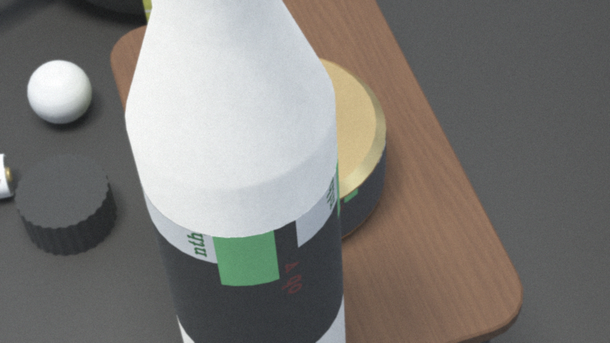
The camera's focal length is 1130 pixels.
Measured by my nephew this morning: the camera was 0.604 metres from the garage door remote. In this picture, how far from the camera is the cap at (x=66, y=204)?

0.651 metres

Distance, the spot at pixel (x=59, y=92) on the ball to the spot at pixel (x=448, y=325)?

0.353 metres

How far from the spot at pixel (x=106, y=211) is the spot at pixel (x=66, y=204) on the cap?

0.024 metres

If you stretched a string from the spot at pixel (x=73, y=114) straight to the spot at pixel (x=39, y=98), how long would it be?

0.023 metres

